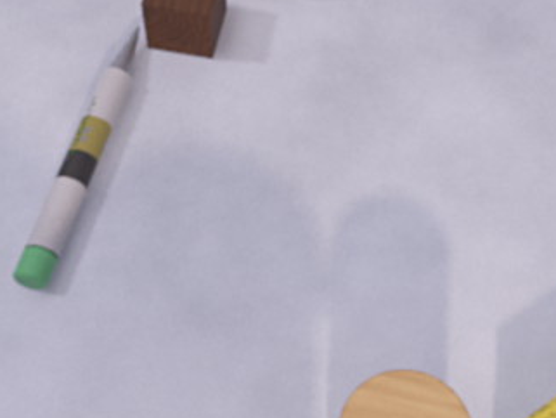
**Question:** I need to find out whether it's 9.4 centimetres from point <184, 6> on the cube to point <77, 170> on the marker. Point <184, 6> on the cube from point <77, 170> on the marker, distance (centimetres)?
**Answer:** ~7.8 centimetres

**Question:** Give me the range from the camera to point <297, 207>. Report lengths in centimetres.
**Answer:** ~36.8 centimetres

